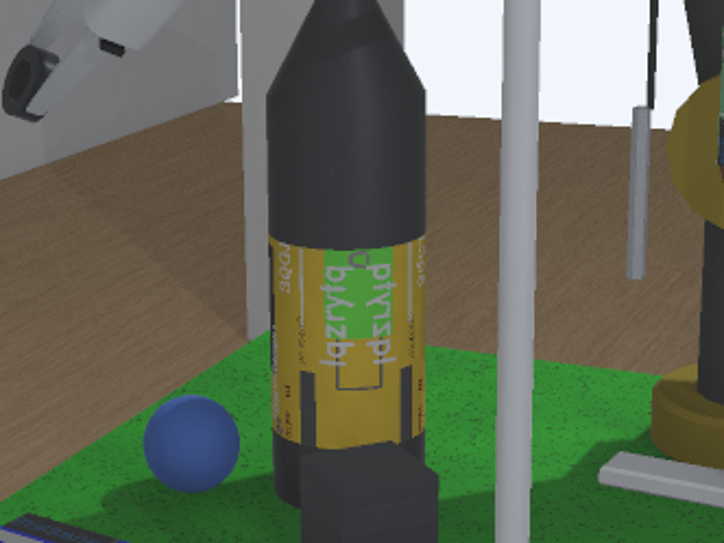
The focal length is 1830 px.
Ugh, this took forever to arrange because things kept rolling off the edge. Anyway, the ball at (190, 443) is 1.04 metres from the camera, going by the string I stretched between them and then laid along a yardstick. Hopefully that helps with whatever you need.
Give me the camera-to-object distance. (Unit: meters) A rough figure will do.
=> It's 1.04 metres away.
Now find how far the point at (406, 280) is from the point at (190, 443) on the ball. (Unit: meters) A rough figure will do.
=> It comes to 0.15 metres.
